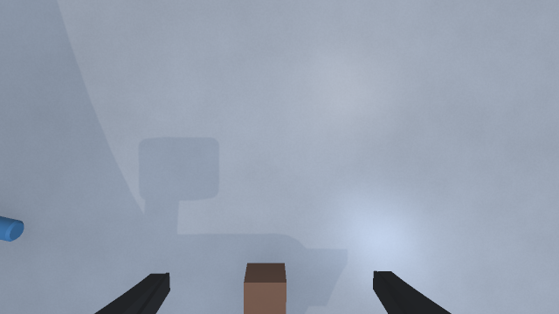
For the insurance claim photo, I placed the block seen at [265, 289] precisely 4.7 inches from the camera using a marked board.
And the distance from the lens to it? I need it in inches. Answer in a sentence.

The z-distance from the camera to the block seen at [265, 289] is 4.7 inches.

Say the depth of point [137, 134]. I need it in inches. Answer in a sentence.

Relative to the camera, point [137, 134] sits at a depth of 5.1 inches.

